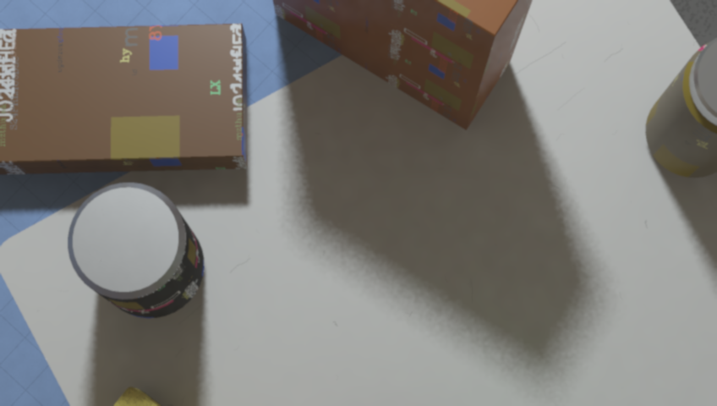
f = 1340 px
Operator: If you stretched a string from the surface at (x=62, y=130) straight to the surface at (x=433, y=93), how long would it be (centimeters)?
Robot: Just about 25.7 cm.
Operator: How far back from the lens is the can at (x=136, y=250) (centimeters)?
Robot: The can at (x=136, y=250) sits about 83 cm away.
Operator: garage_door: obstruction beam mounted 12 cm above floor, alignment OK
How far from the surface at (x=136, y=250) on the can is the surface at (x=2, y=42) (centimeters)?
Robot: Estimated: 20.7 cm.
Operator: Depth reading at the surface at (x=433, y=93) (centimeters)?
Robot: 92.3 cm from the camera.
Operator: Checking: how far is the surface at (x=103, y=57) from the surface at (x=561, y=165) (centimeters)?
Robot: approx 33.1 cm
